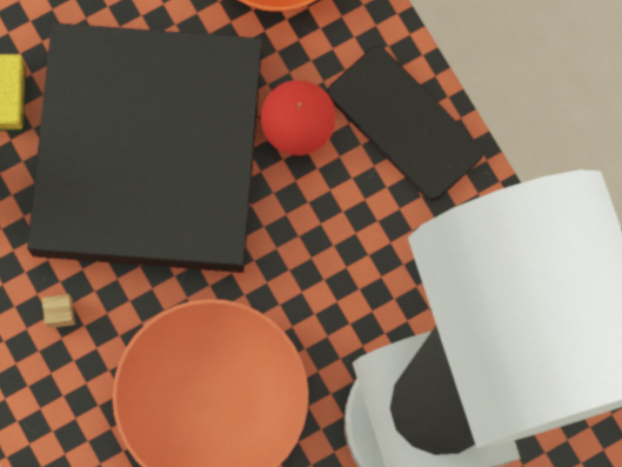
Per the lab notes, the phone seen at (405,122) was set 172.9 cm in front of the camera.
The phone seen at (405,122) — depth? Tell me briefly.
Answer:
172.9 cm.
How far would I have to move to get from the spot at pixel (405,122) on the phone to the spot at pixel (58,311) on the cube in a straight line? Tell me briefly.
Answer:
I get 43.7 cm.
